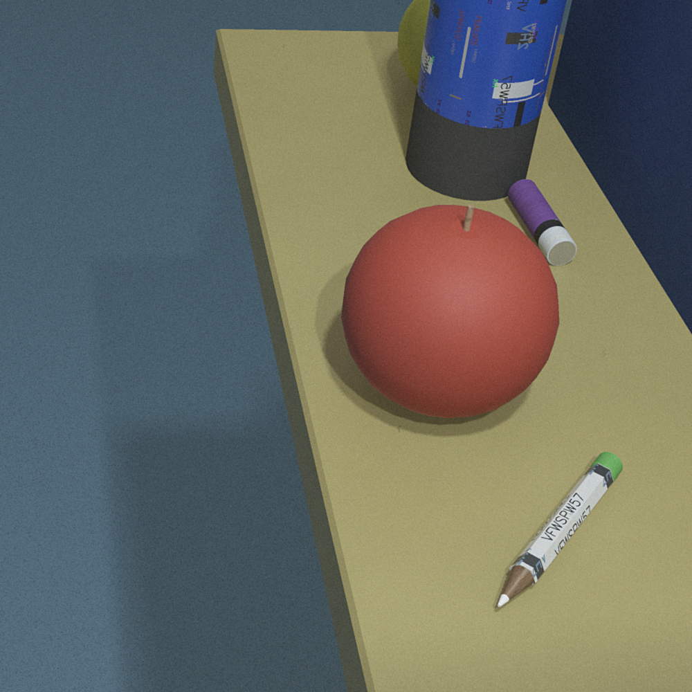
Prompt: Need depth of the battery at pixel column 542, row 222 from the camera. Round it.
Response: 63 centimetres

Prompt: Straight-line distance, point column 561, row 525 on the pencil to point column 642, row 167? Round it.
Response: 21 centimetres

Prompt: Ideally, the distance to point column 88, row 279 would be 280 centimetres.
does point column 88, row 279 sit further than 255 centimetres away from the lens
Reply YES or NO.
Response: NO

